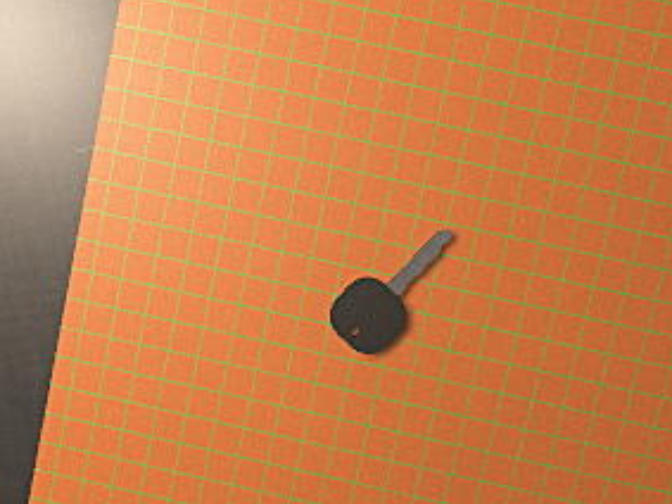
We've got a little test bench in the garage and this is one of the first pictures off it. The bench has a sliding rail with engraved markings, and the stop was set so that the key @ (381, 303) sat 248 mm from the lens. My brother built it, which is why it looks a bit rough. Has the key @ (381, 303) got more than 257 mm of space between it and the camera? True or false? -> False
